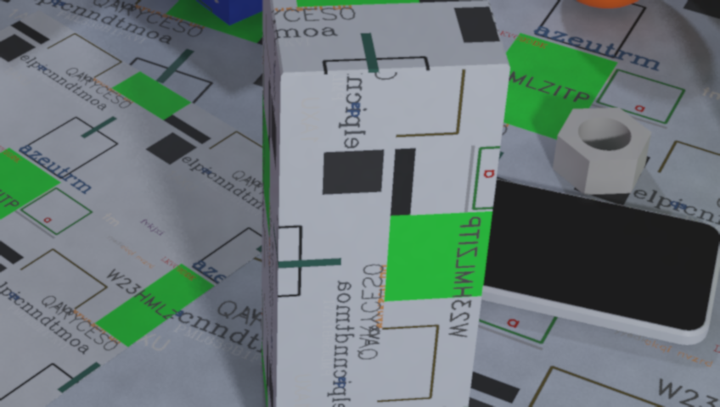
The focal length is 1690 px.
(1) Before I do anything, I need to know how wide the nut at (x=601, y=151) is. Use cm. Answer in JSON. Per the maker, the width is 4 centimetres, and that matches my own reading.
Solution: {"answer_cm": 4}
